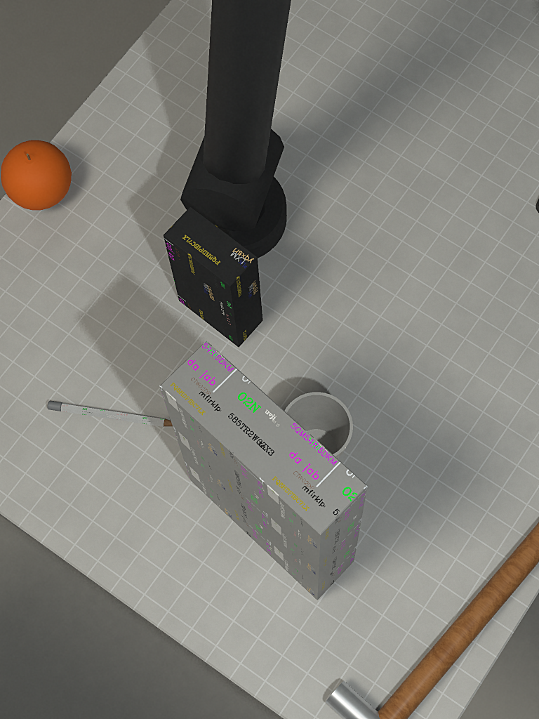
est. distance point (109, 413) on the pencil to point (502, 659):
107.9cm
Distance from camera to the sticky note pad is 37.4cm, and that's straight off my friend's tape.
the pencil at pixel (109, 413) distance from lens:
130.8cm
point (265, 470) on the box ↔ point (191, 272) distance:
31.6cm
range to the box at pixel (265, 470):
98.5cm
